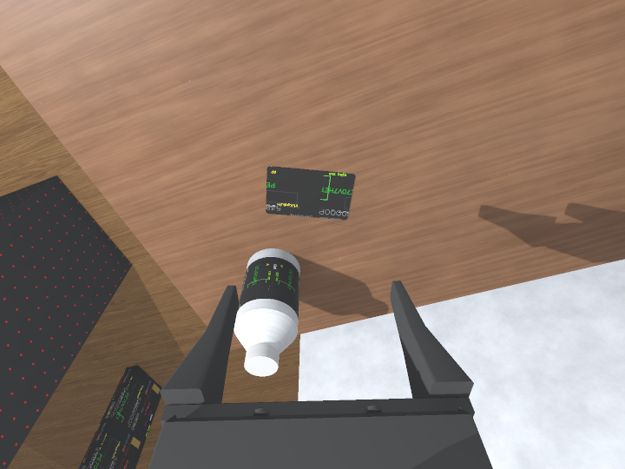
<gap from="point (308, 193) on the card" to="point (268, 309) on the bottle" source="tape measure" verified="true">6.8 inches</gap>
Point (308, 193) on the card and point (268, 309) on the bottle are 6.8 inches apart.
